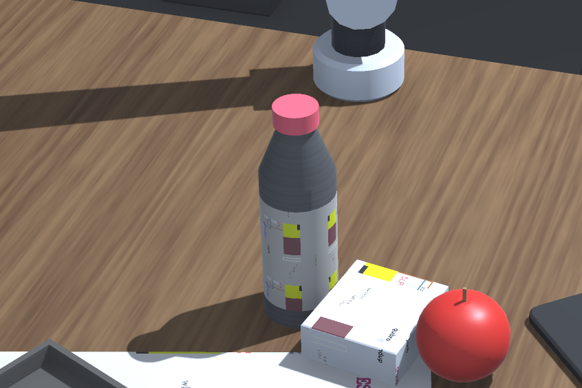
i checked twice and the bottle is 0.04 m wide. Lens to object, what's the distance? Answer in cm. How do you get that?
Actual span = 4.0 cm (given)
Endpoints: (260, 212), (336, 209)
Span in pixels = √((336 − 260)² + (212 − 209)²) = 76 px
Focal length ≈ 1820 px
Distance = focal length × actual span / span in pixels = 1820 × 4.0 / 76 = 95.8 cm
